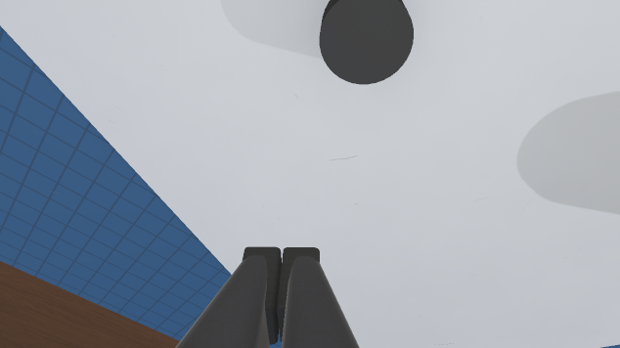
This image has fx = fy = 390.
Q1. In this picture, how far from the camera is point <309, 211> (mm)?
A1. approx. 250 mm

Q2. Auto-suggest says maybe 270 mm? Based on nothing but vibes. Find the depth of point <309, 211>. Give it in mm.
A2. approx. 250 mm

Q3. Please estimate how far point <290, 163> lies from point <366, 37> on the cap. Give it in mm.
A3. approx. 91 mm

